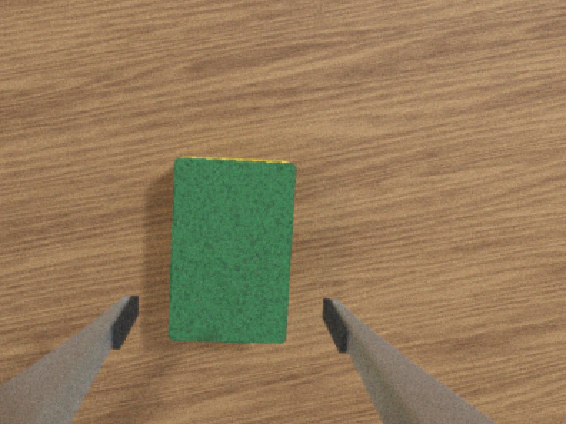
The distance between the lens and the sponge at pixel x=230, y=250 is 20.2 cm.
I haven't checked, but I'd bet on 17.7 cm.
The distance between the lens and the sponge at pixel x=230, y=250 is 20.2 cm.
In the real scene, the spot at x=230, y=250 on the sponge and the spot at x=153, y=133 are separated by 7.6 cm, point to point.
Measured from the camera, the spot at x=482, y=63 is 23.7 cm away.
